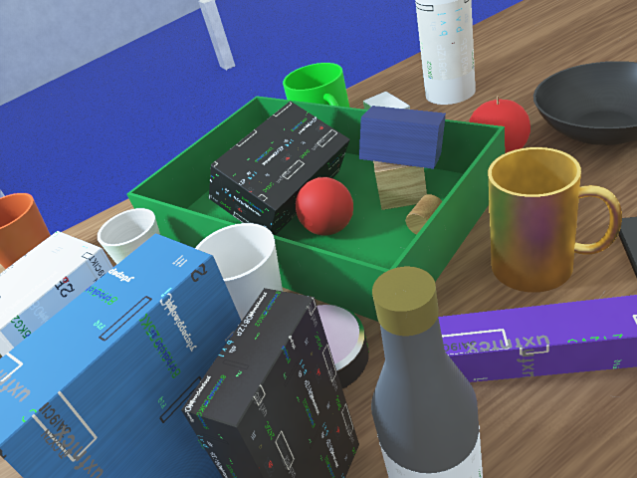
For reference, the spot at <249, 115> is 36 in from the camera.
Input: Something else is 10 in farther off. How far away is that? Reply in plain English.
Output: That comes to 46 in.
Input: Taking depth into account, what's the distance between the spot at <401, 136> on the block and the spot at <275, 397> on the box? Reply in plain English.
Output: It comes to 16.3 in.
